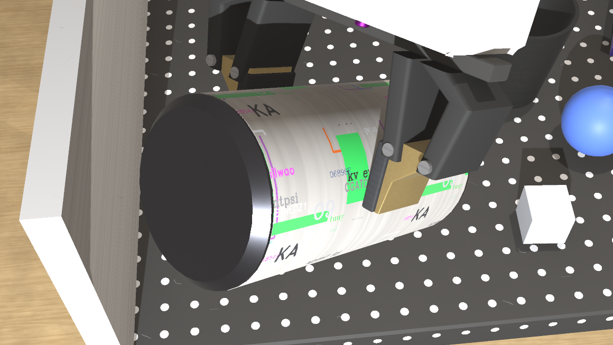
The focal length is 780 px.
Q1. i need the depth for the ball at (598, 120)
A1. 59.2cm

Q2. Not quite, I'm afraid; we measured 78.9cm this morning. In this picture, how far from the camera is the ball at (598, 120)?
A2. 78.9cm

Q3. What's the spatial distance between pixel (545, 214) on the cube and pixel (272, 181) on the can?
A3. 49.8cm

